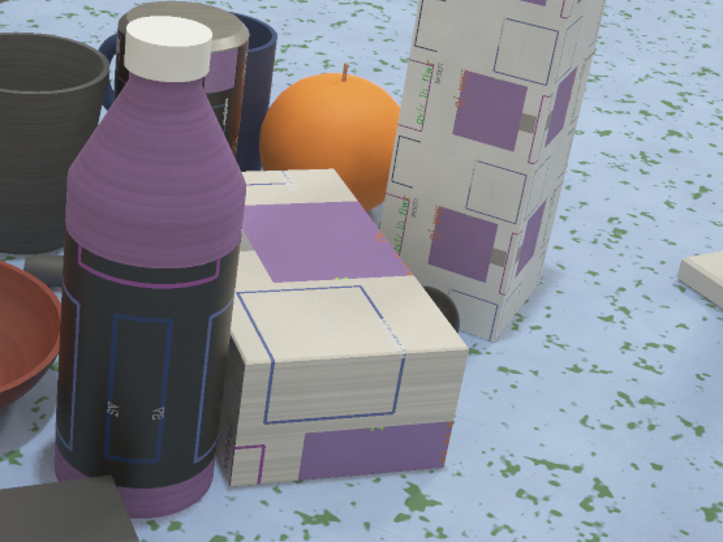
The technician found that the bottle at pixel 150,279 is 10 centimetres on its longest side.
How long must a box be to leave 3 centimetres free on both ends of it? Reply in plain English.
It works out to 16 centimetres.
